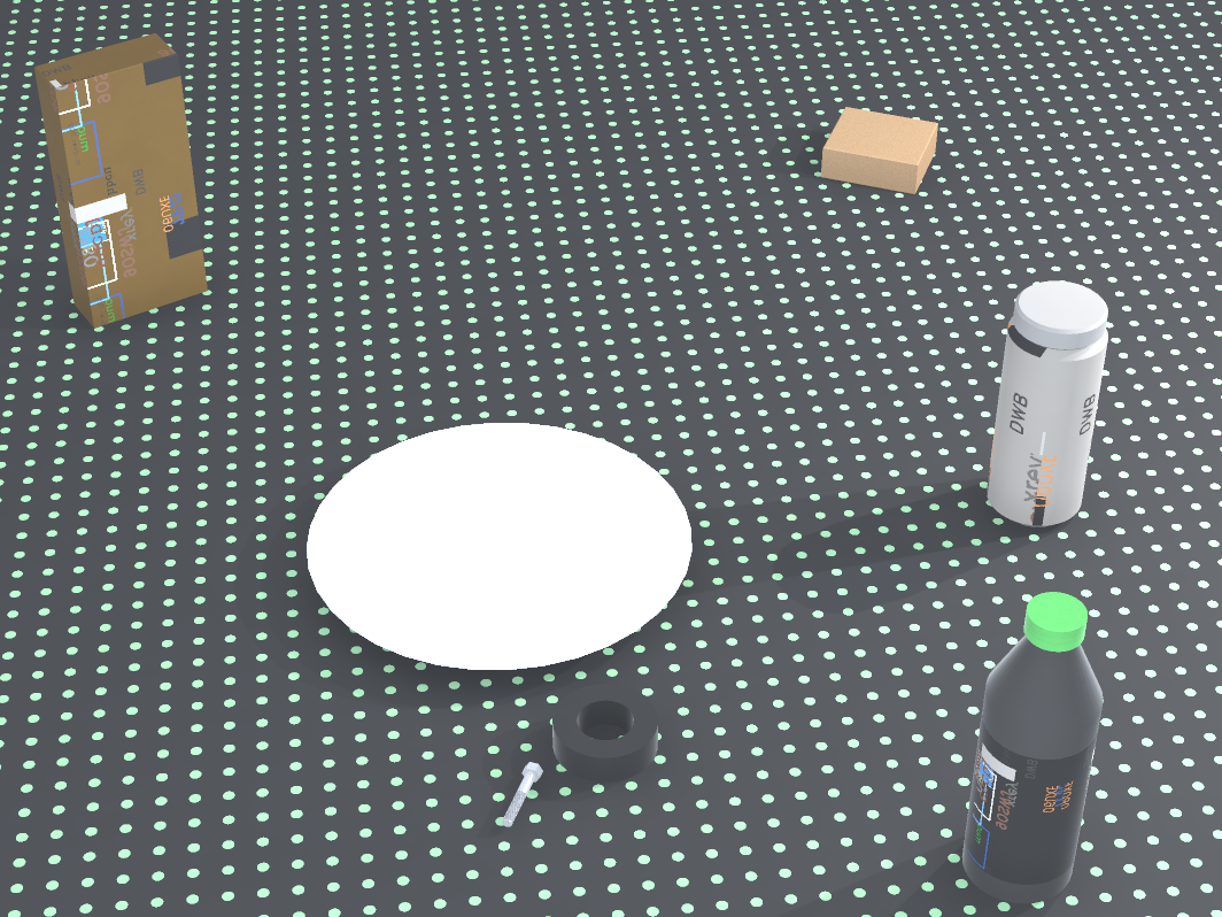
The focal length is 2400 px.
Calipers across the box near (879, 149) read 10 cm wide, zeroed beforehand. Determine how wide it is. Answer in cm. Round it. 10 cm wide.
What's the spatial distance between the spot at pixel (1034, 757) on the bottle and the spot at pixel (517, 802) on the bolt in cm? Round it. It comes to 36 cm.
